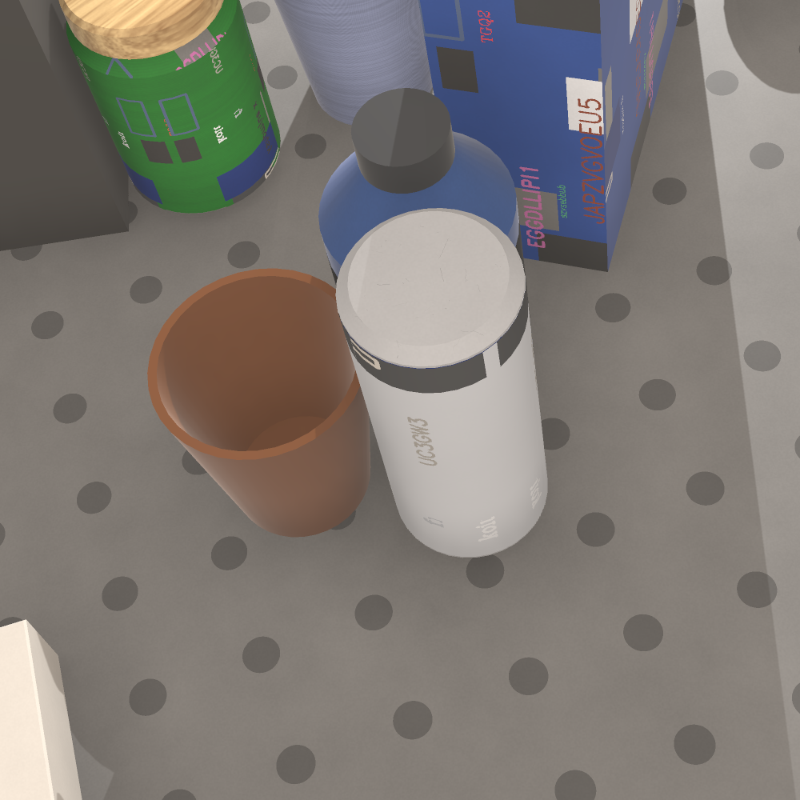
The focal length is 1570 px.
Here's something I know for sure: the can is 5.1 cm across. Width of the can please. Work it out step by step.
Physical size = 5.1 cm, as given
Answer: 5.1 cm
